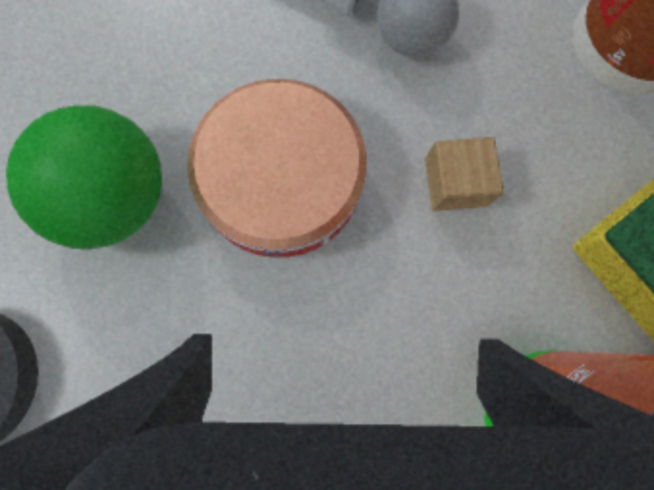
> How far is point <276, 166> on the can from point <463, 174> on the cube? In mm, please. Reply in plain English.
Estimated: 89 mm.
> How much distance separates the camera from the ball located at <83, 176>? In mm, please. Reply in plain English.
Estimated at 217 mm.
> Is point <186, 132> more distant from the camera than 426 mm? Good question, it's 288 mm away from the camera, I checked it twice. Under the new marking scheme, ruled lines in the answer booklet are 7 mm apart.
nope
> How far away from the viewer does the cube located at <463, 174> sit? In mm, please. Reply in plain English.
The camera is 258 mm from the cube located at <463, 174>.
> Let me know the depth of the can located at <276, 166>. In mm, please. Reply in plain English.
That's 250 mm.
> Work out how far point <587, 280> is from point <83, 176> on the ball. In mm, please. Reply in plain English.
I get 243 mm.
